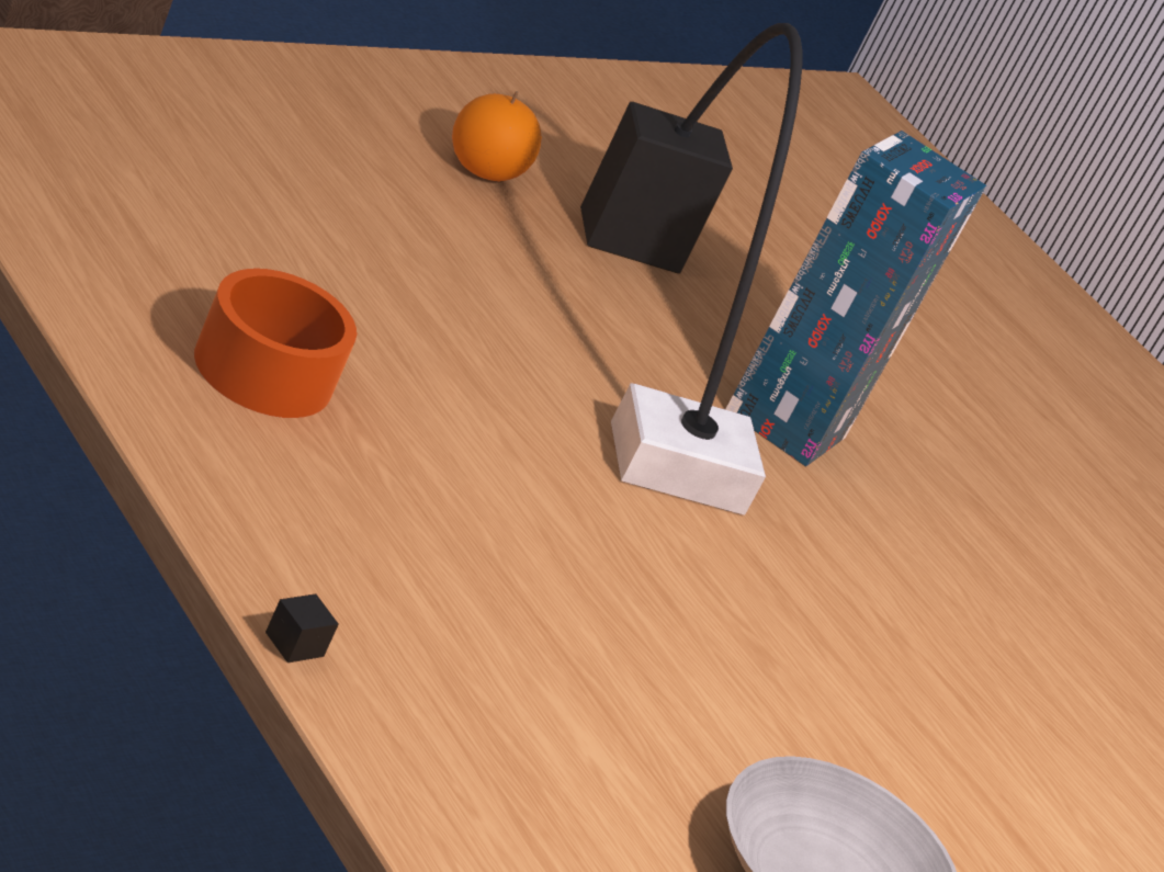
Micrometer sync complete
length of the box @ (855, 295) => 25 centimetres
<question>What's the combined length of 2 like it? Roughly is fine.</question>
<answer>50 centimetres.</answer>
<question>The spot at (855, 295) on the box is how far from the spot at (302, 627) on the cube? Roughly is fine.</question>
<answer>56 centimetres.</answer>
